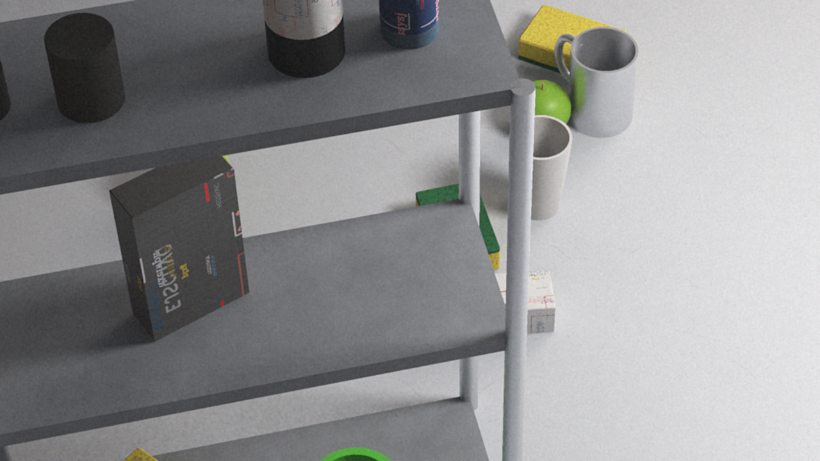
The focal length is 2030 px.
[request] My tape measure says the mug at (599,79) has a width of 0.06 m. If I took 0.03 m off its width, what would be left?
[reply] 0.03 m
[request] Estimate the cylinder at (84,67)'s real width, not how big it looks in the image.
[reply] 0.04 m
